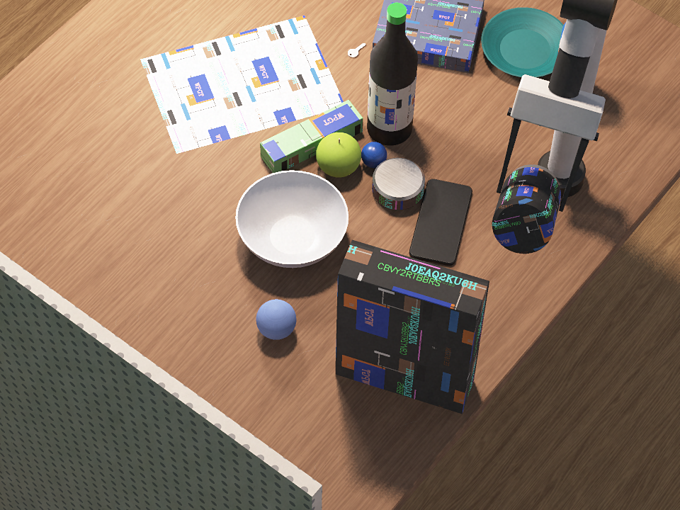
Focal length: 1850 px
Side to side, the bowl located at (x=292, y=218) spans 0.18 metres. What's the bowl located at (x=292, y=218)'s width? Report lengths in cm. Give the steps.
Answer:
Actual size = 18.0 cm (given)
Answer: 18.0 cm
